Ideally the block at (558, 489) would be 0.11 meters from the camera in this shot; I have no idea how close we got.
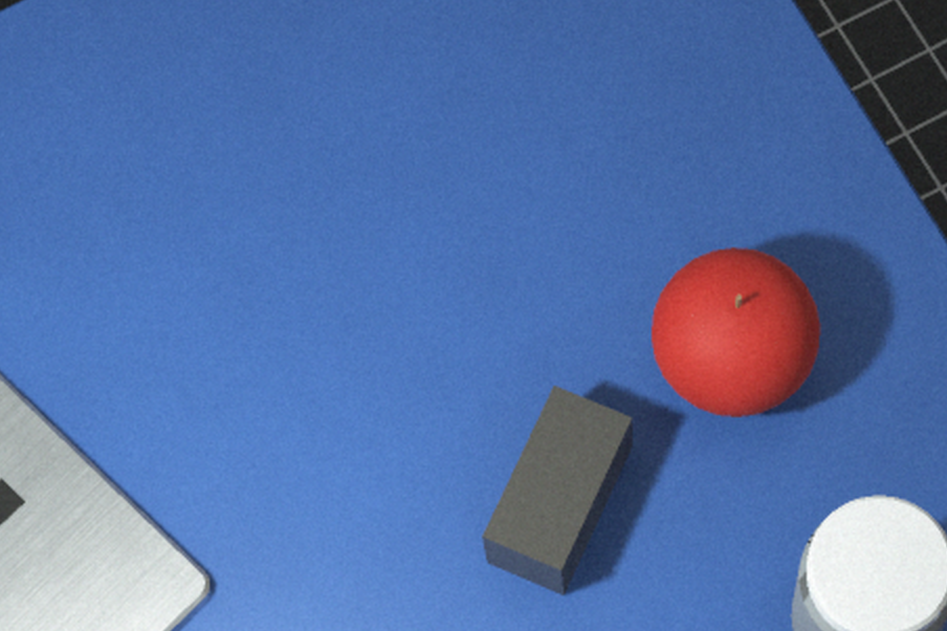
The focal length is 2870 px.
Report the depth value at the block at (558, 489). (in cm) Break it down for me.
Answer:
True span: about 4.3 cm
Edge pixels: (515, 470), (602, 510)
Apparent span = sqrt((602 - 515)^2 + (510 - 470)^2) = 96 px
Depth = focal length * true span / apparent span = 2870 * 4.3 / 96 = 128.6 cm
